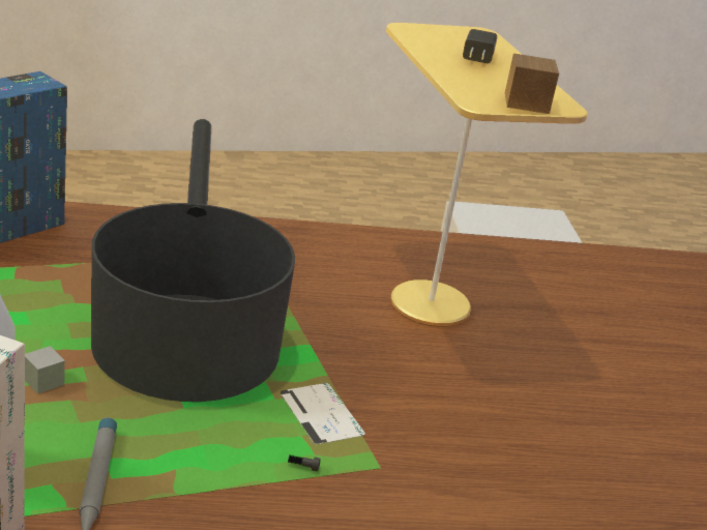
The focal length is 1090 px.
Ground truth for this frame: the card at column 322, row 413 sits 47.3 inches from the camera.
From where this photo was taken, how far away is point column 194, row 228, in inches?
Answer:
Point column 194, row 228 is at a depth of 52.2 inches.
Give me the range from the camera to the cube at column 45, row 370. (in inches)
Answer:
The cube at column 45, row 370 sits 45.4 inches from the camera.
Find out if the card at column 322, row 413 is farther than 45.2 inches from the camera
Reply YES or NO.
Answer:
YES
